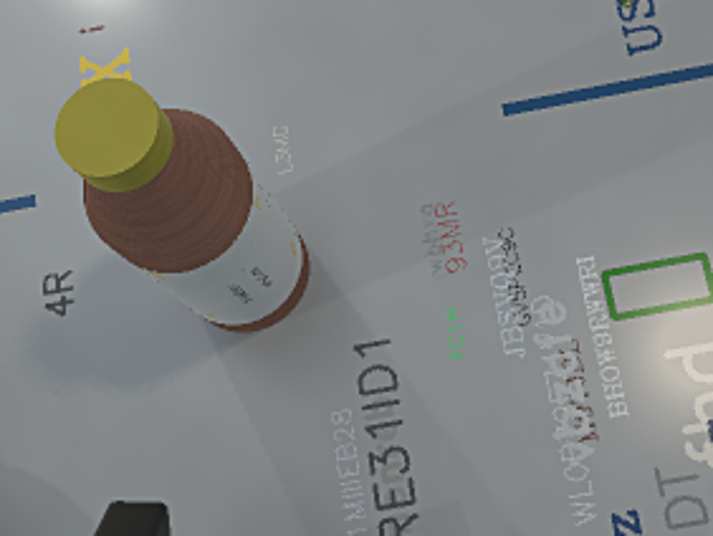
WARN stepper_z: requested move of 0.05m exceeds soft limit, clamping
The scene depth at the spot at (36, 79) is 0.5m.
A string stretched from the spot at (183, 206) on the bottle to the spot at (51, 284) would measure 0.16m.
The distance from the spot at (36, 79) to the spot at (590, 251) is 0.26m.
